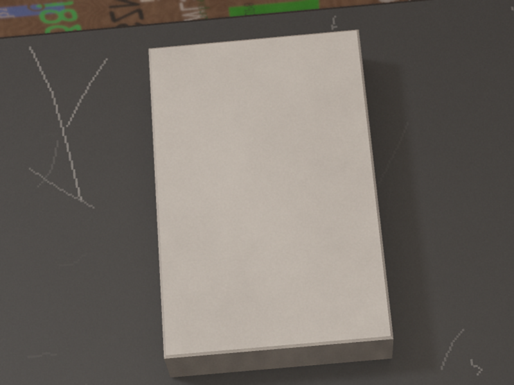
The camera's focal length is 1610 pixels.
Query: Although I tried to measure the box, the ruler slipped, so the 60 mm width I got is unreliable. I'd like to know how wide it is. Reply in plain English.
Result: The box has a width of 73 mm.
